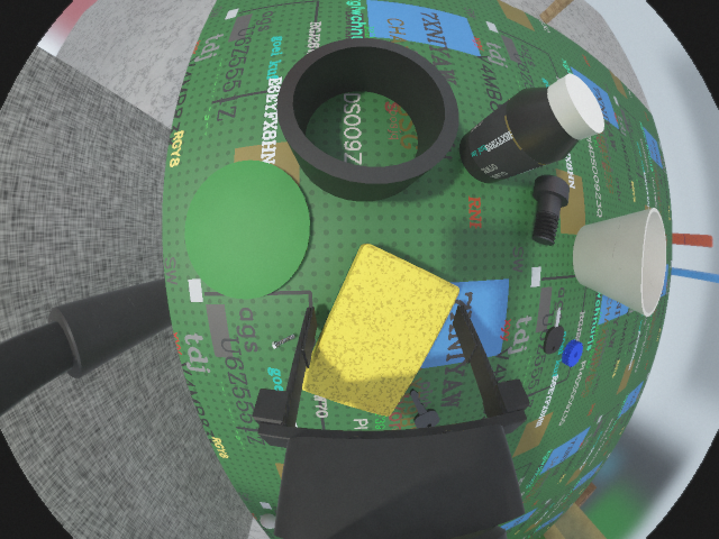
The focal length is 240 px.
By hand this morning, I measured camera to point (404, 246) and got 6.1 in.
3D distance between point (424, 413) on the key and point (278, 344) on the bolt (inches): 4.9
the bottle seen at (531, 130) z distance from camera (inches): 3.2
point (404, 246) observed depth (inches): 6.1
